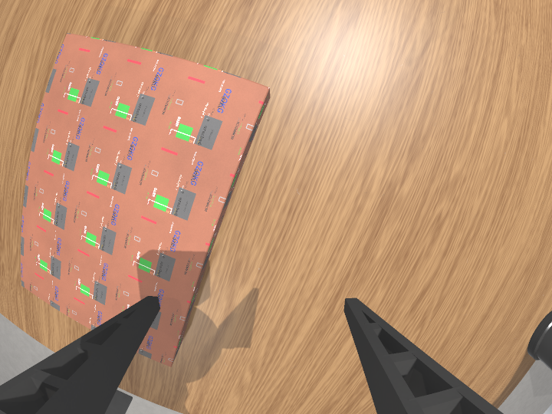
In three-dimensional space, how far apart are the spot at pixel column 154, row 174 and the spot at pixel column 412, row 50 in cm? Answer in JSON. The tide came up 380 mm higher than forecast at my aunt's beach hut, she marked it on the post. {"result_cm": 23.7}
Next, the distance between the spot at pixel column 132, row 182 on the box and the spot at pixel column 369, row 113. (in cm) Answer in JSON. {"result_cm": 19.2}
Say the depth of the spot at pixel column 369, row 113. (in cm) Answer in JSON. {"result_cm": 21.8}
